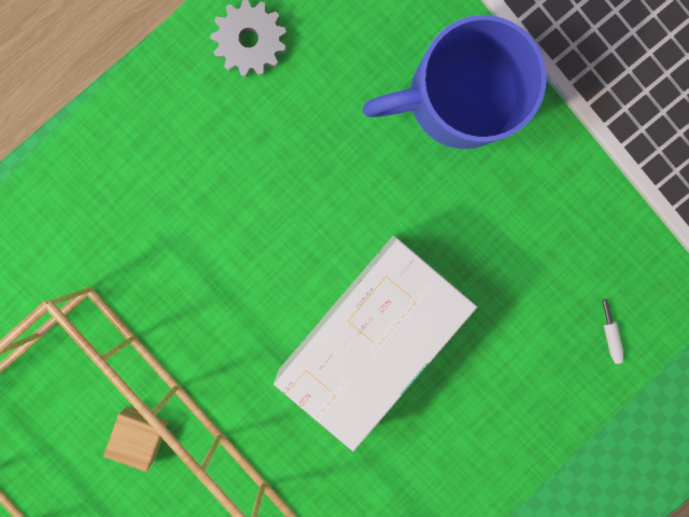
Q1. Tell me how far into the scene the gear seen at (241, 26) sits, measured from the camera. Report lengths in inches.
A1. 33

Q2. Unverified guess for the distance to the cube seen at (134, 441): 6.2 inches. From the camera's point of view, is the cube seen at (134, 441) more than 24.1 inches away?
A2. yes

